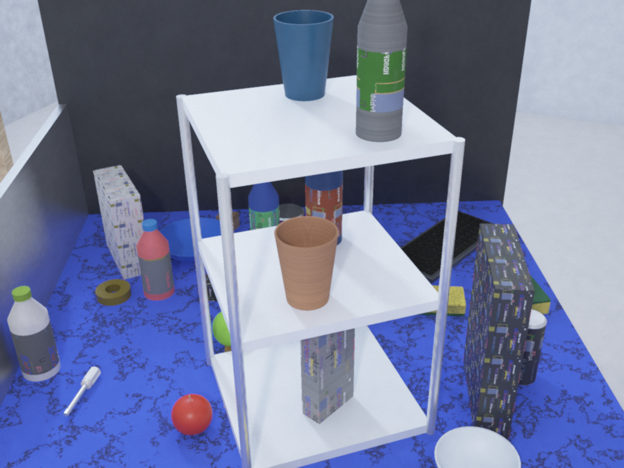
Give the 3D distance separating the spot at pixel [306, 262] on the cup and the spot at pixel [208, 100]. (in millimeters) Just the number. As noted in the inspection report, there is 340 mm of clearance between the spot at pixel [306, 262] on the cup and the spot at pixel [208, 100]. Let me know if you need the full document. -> 340
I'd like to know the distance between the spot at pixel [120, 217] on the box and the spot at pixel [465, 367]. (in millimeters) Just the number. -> 894
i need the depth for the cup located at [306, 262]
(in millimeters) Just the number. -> 1134
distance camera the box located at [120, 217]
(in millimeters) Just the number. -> 1761
